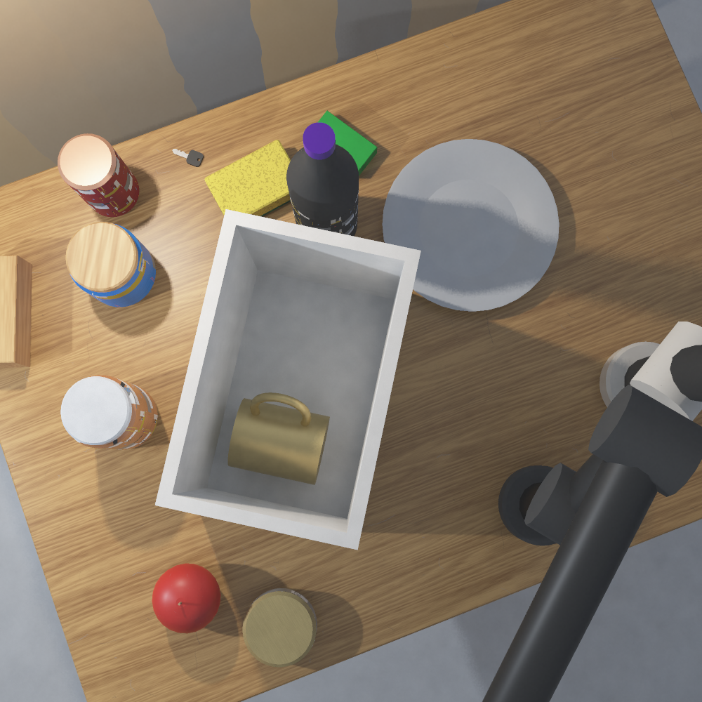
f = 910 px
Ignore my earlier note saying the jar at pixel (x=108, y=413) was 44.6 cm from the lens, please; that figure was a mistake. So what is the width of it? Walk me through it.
Depth: about 98.1 cm
Endpoints: (109, 376), (109, 448)
Span in the image = 448 - 376 = 72 px
Actual span = depth * span in the image / focal length = 98.1 * 72 / 910 = 7.8 cm
